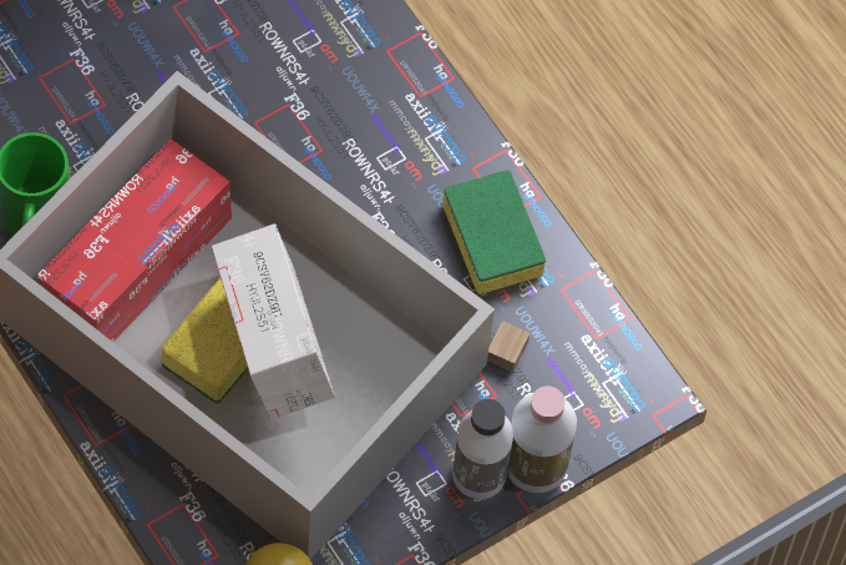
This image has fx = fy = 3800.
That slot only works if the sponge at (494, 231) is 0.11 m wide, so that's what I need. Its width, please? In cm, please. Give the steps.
Distance ≈ 357.1 cm
Edges: (458, 245), (529, 218)
Apparent size = √((529 − 458)² + (245 − 218)²) = 76 px
Physical size = distance × apparent size / focal length = 357.1 × 76 / 3800 = 7.1 cm
